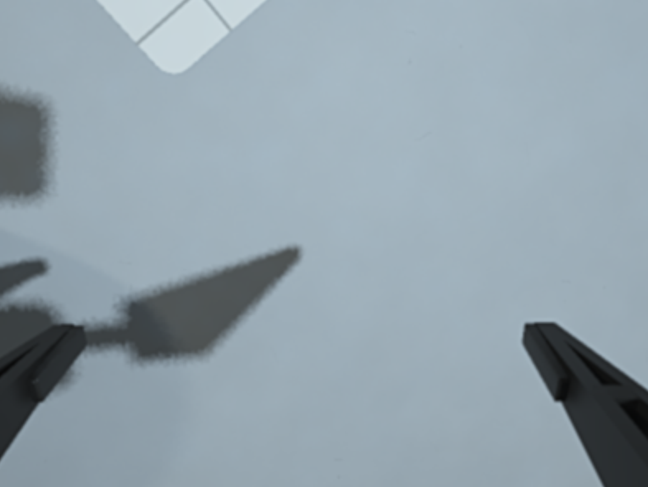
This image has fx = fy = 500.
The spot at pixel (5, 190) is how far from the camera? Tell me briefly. Looks like 0.193 m.
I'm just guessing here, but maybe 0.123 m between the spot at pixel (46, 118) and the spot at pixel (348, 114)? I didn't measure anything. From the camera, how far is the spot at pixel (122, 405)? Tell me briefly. It's about 0.237 m away.
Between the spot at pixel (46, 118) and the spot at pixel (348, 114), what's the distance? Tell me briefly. About 0.117 m, straight-line.
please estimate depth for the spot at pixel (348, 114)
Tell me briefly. 0.208 m, roughly.
